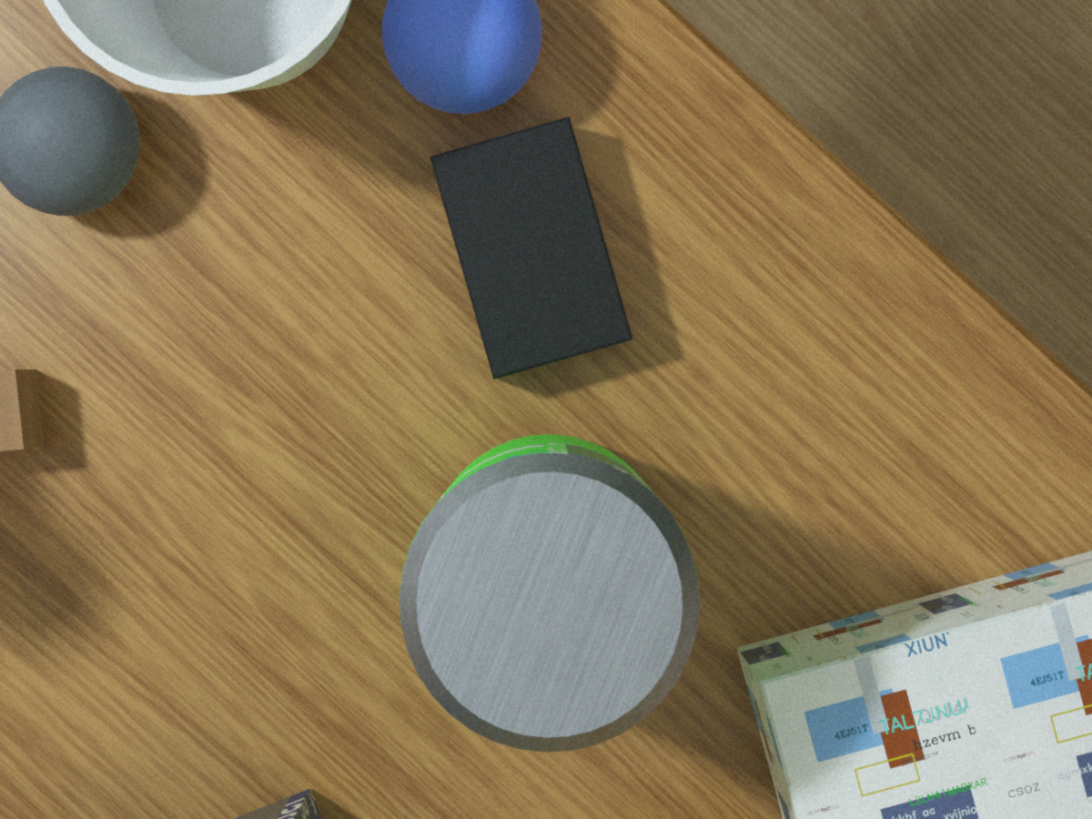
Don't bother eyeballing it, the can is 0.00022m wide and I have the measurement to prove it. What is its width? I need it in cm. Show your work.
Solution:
0.00022m can't be right, so I'll go by the picture.
Depth ≈ 42.7 cm
Opposite edges: (438, 703), (657, 496)
Span in the image = √((657 − 438)² + (703 − 496)²) = 301 px
Focal length ≈ 1950 px
Actual span = depth × span in the image ÷ focal length = 42.7 × 301 ÷ 1950 = 6.6 cm
